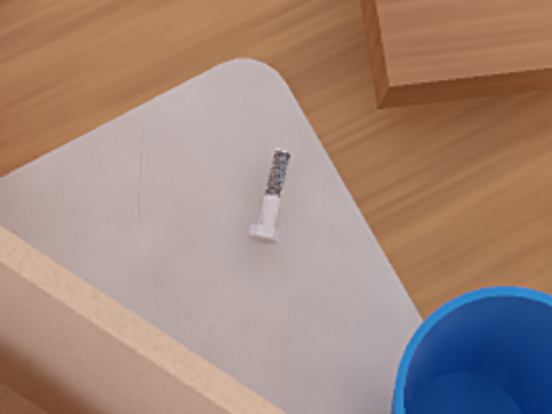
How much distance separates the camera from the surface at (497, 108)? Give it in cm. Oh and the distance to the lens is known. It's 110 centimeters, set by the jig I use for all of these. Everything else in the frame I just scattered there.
110
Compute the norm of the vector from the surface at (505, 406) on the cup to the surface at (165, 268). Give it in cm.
15.3
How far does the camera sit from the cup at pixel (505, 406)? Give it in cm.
106.6
